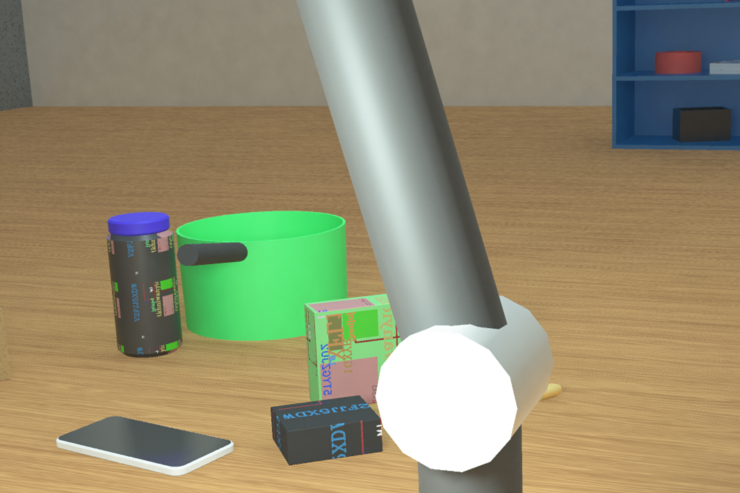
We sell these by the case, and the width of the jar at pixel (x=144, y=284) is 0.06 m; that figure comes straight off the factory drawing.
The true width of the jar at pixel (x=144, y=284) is 0.06 m.
